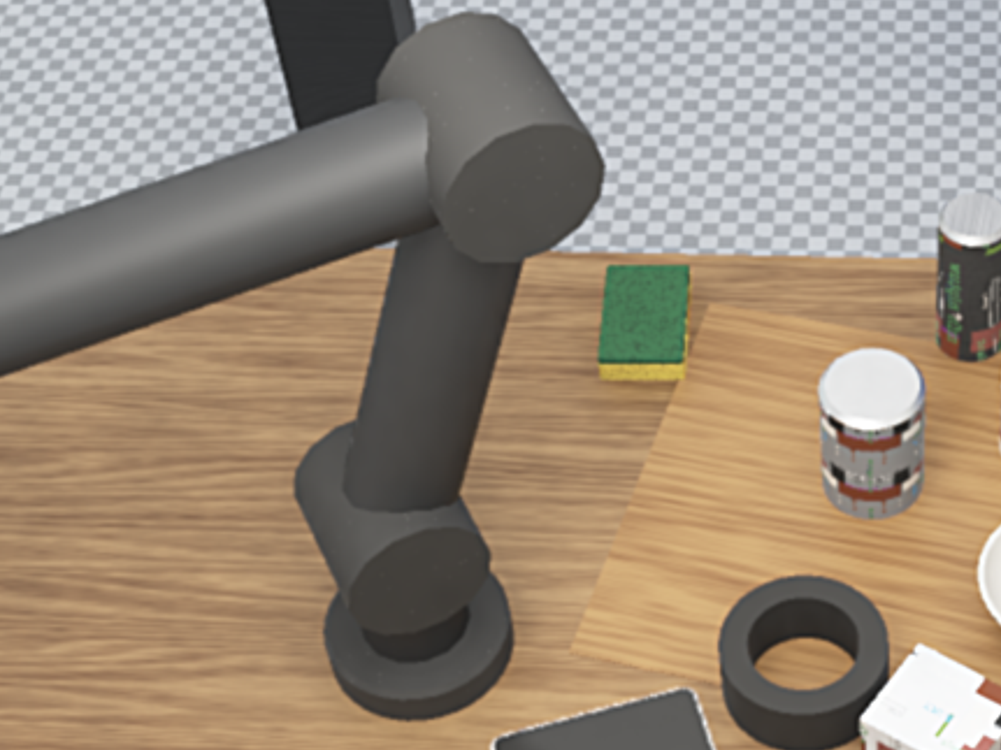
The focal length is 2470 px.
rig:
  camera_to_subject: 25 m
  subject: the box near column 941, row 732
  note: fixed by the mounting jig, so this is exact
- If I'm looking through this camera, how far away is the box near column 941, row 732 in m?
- About 1.59 m, going by the photo. Is 25 m a typo?
